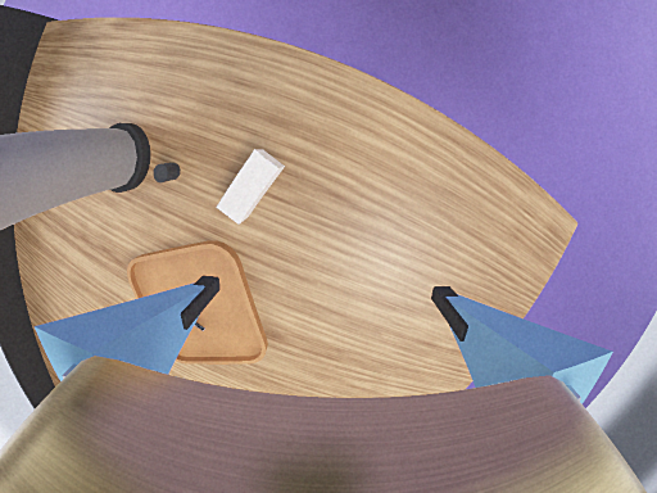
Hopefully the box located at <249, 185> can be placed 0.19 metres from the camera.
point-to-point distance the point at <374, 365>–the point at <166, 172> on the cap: 0.373 metres
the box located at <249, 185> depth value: 0.251 metres
